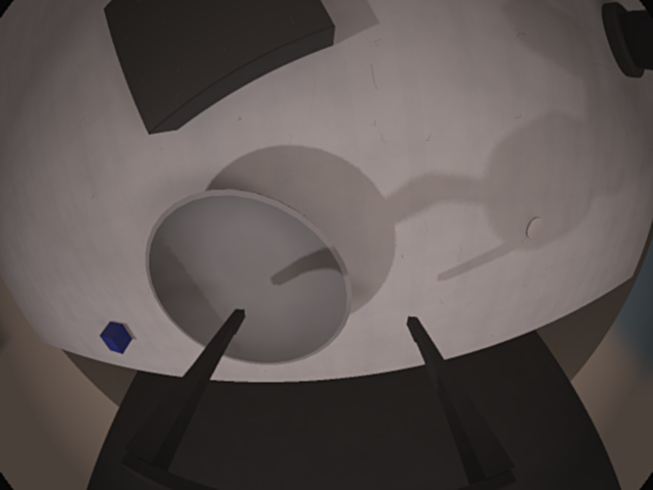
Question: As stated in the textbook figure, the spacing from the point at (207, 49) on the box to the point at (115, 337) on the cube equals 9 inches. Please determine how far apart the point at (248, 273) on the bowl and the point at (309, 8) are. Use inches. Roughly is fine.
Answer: 5

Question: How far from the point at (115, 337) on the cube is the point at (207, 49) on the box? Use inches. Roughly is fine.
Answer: 9

